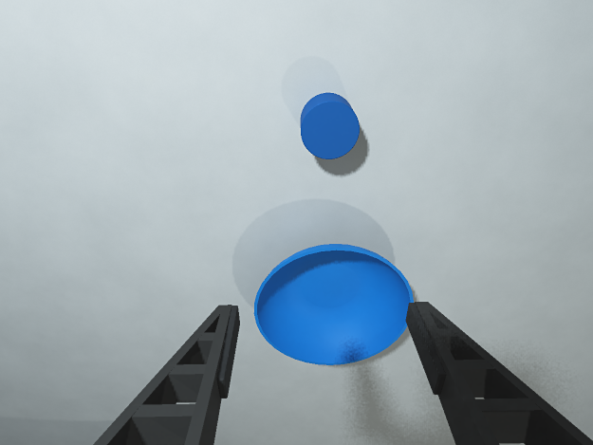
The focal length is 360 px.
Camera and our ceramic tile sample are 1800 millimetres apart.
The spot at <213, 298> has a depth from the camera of 392 millimetres.
